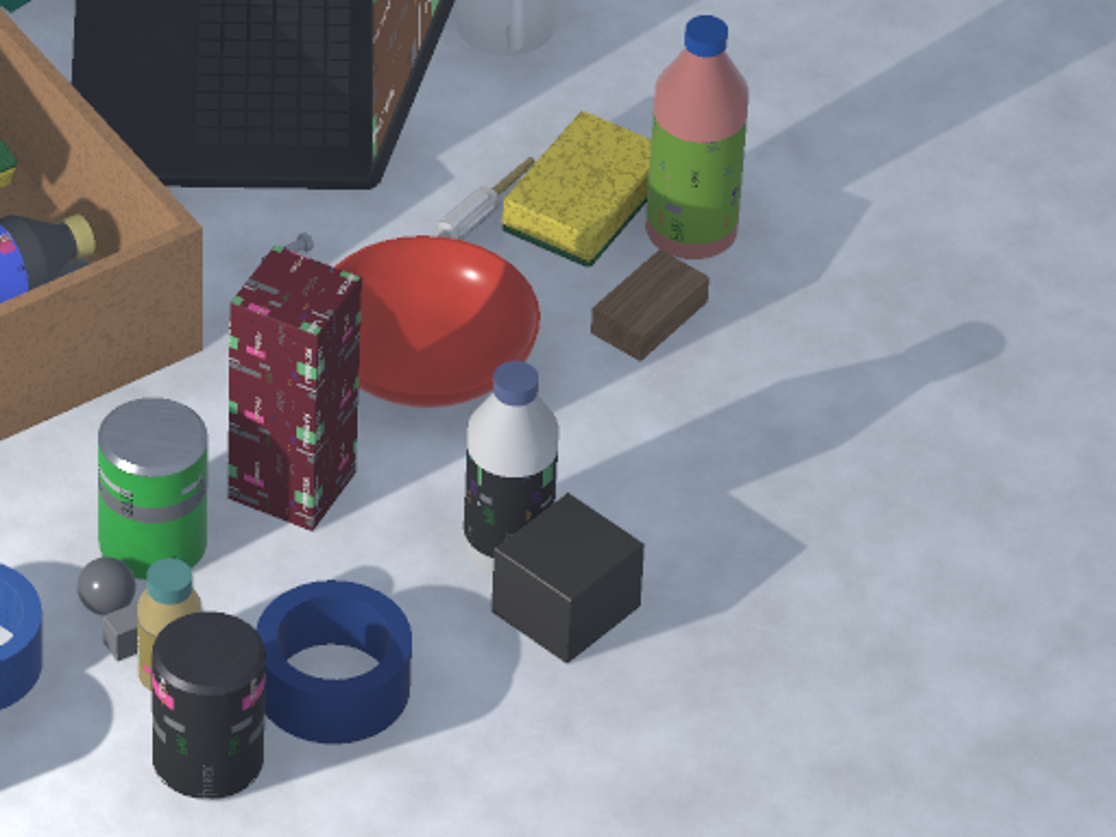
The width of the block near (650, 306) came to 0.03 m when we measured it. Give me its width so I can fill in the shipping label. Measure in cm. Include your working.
Actual size = 3.0 cm (given)
So the width is 3.0 cm.
